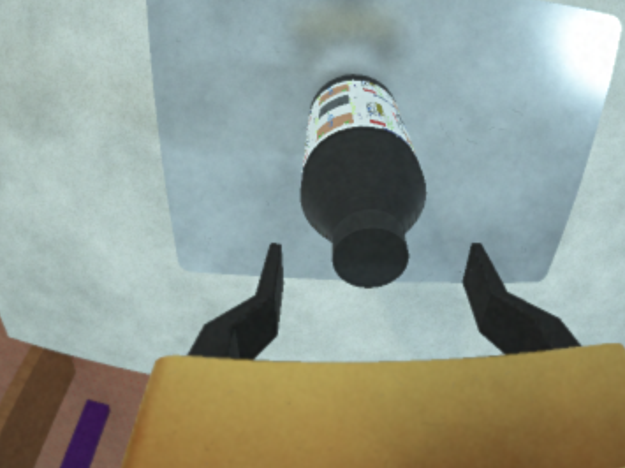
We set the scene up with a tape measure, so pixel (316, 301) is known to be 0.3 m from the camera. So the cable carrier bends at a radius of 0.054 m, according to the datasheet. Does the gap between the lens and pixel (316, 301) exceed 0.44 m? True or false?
false
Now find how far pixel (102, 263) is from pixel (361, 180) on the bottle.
0.221 m
